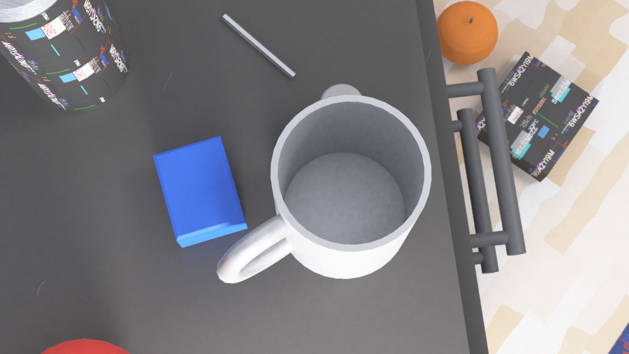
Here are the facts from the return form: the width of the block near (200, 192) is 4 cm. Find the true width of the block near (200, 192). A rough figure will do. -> 4 cm wide.
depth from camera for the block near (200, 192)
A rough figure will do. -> Depth: 57 cm.
